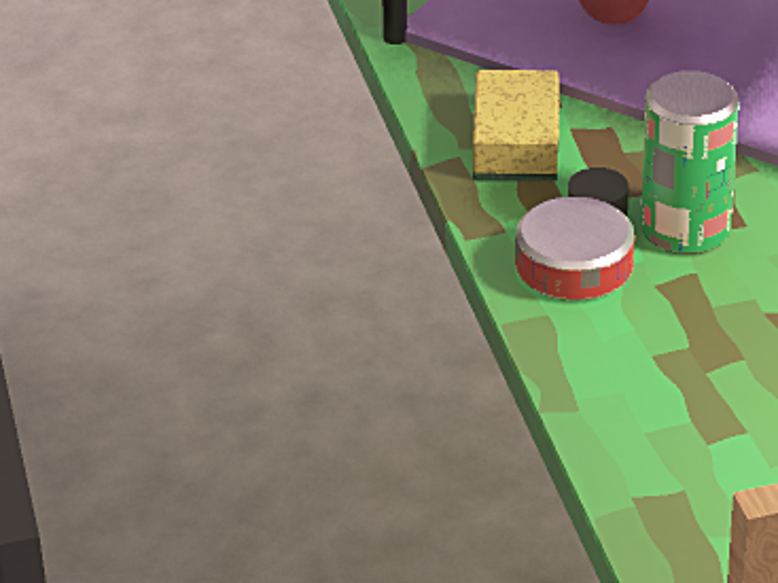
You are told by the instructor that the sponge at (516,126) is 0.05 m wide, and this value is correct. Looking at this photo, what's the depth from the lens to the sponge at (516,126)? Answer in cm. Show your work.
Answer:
Physical span = 5.0 cm (as stated)
Opposite edges: (473, 126), (556, 126)
Apparent span = 556 - 473 = 83 px
Focal length ≈ 2490 px
Depth = focal length · physical span / apparent span = 2490 · 5.0 / 83 = 150.0 cm
